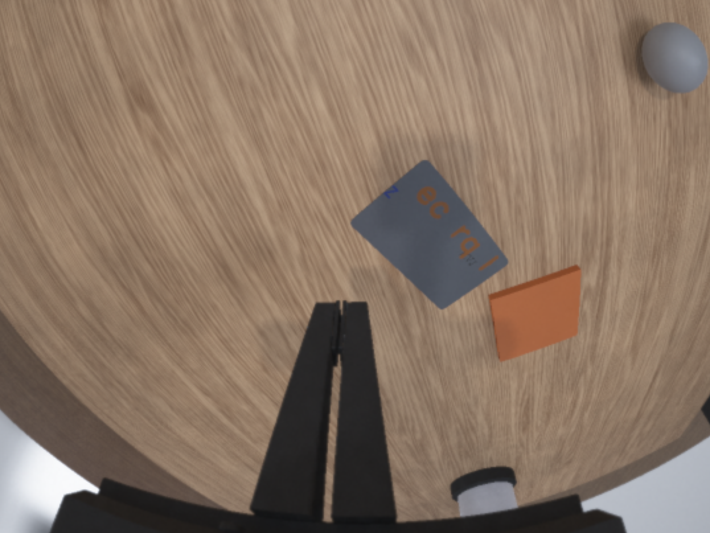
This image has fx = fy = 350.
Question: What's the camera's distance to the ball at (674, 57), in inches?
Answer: 3.7

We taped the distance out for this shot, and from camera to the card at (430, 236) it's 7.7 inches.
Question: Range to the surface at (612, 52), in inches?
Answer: 5.1

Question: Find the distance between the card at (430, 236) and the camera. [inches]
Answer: 7.7

